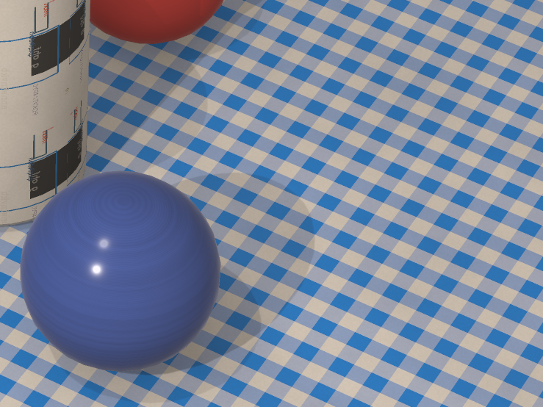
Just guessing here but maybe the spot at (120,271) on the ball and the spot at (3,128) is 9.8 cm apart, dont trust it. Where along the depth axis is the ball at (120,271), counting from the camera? 105.1 cm.
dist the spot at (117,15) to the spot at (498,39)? 14.8 cm.
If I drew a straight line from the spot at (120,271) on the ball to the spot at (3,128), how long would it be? 8.1 cm.
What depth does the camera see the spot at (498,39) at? 122.3 cm.
